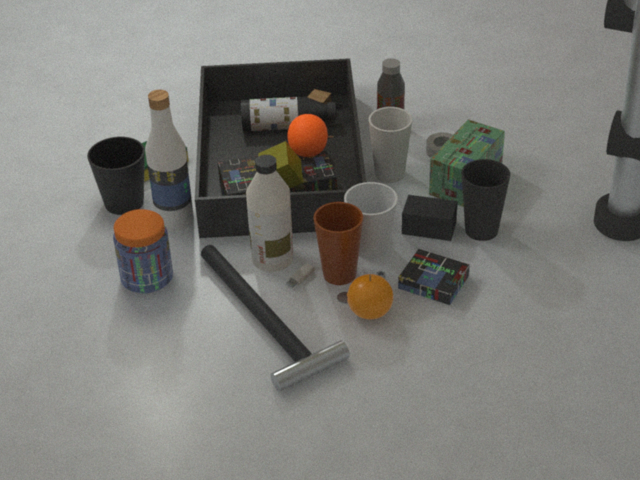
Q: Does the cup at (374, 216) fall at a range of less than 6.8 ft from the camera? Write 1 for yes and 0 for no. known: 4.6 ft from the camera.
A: 1
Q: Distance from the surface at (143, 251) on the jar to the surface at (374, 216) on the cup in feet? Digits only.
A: 0.9
